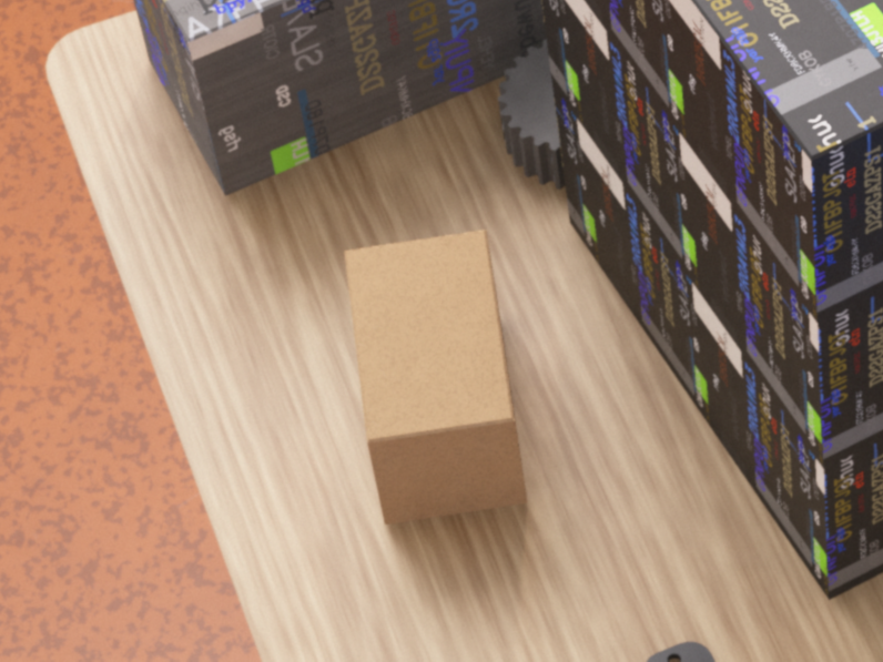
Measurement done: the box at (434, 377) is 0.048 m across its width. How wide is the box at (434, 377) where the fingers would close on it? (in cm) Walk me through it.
Real size ≈ 4.8 cm (as stated)
No estimate is needed, so the answer is 4.8 cm.
